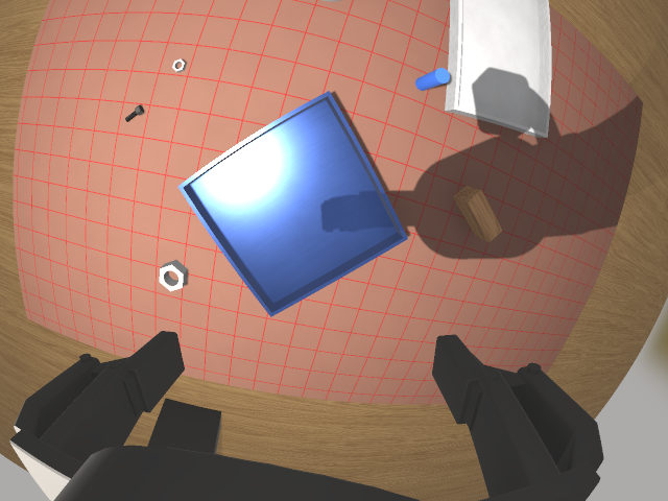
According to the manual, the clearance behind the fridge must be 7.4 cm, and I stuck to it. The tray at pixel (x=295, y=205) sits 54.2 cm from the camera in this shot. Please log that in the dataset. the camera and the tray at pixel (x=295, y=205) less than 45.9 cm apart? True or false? False
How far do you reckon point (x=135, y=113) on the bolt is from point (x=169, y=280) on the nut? 33.2 cm
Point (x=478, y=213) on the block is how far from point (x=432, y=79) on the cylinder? 26.1 cm
